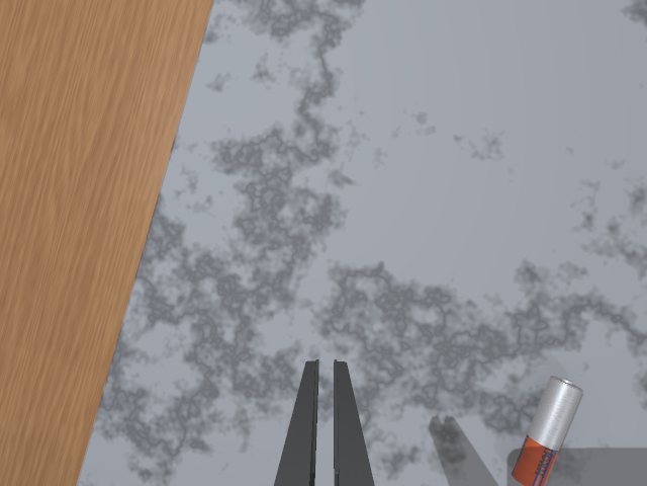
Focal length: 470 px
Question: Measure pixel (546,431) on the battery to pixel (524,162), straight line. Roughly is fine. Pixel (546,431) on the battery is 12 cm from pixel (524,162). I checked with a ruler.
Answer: 12 cm

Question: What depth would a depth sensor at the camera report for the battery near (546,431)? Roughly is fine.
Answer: 20 cm

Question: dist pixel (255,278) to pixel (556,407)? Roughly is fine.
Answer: 15 cm

